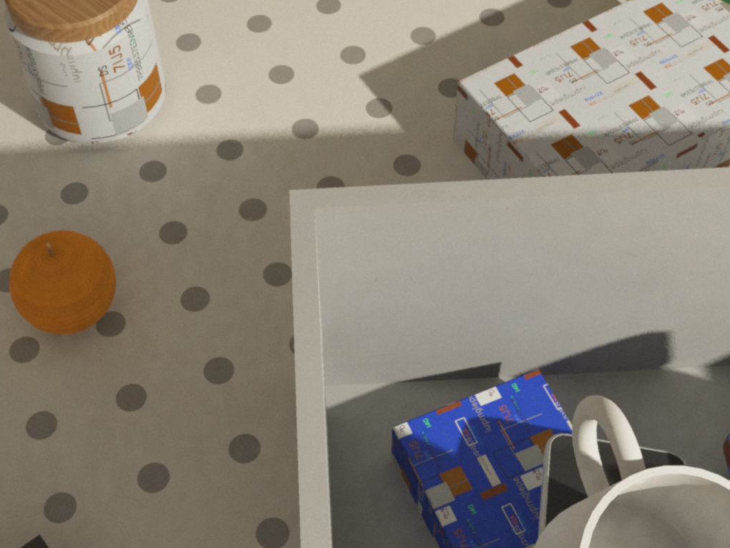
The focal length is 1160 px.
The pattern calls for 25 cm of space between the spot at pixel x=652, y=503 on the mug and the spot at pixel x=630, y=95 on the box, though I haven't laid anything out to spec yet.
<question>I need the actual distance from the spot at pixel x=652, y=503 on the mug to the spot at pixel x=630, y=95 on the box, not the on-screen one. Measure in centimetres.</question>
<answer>about 29.4 cm</answer>
